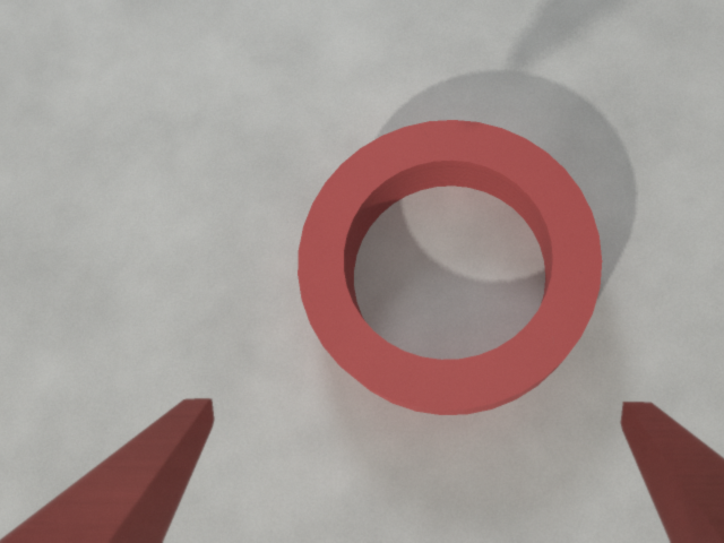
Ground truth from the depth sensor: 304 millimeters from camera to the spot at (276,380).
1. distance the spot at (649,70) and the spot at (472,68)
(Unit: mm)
87
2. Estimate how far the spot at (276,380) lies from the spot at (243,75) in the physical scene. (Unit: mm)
161
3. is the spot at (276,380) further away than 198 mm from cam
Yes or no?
yes
